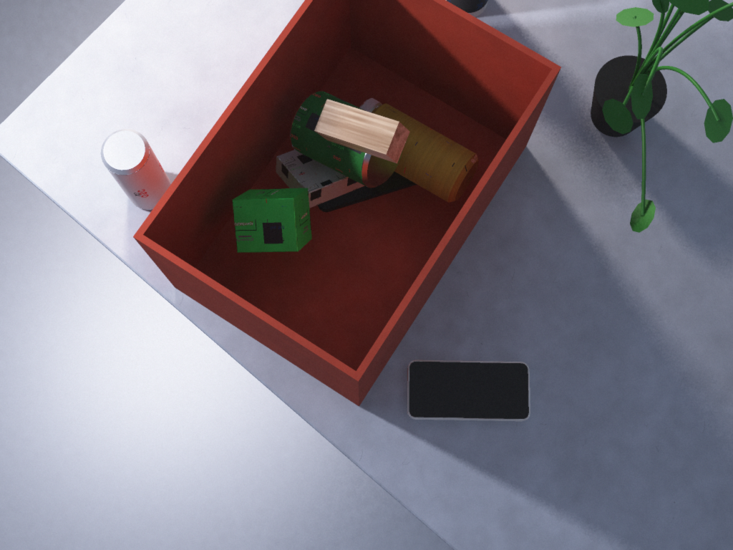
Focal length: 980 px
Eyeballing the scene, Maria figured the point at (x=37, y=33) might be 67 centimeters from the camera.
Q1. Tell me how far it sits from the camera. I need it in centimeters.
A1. 220.6

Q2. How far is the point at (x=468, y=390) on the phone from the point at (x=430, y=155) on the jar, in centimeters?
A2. 27.2

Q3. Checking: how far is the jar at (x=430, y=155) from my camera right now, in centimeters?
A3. 110.7

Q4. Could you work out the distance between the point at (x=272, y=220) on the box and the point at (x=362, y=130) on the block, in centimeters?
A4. 14.1

